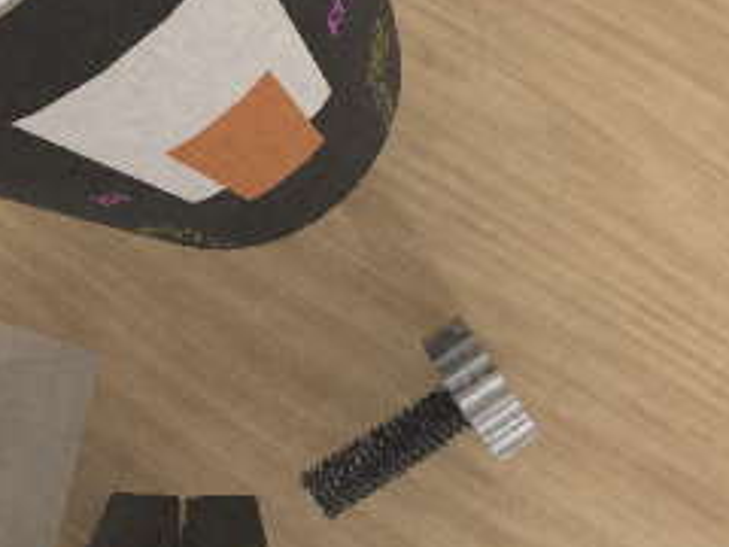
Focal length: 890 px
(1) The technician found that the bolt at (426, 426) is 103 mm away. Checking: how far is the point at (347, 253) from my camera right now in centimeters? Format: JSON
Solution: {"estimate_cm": 11.6}
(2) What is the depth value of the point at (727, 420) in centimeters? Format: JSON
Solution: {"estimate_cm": 11}
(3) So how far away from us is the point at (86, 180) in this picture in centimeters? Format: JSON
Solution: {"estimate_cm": 5.8}
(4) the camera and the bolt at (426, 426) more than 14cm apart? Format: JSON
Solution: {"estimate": false}
